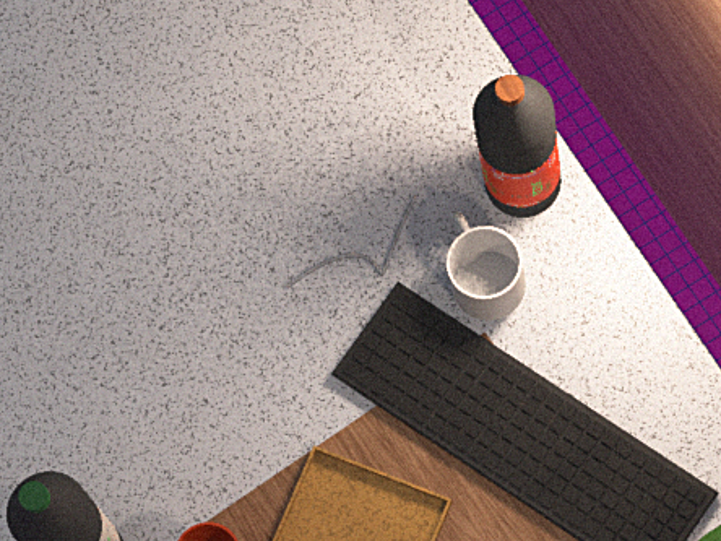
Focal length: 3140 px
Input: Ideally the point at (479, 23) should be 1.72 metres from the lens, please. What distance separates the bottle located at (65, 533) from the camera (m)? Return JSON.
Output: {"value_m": 3.26}
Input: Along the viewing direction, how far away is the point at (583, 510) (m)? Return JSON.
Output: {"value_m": 3.45}
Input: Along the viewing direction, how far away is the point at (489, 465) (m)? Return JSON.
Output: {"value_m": 3.48}
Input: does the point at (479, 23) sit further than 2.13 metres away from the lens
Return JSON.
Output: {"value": true}
